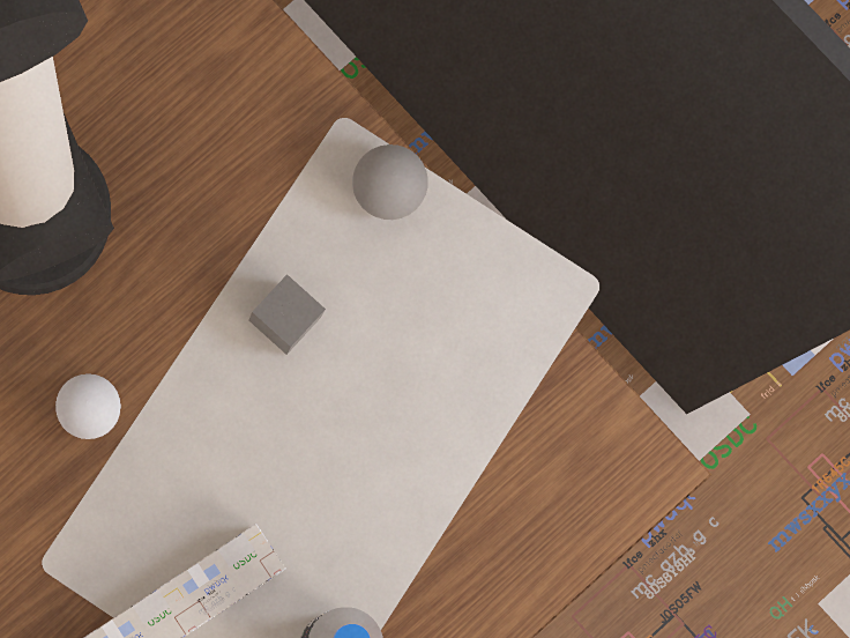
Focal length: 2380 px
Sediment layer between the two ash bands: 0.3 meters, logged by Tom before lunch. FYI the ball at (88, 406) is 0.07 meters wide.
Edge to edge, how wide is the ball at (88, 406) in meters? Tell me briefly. The true width of the ball at (88, 406) is 0.07 m.
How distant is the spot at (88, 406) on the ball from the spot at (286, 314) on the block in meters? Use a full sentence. Measured point to point, the spot at (286, 314) on the block and the spot at (88, 406) on the ball are 0.24 m apart.
